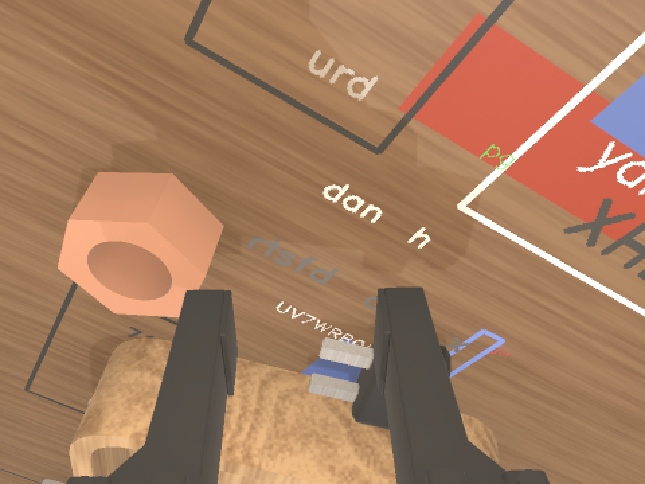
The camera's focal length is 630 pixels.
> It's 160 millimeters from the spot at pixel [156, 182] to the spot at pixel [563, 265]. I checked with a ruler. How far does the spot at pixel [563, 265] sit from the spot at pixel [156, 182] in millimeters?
I get 160 millimeters.
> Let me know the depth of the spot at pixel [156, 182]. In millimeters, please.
Depth: 236 millimeters.
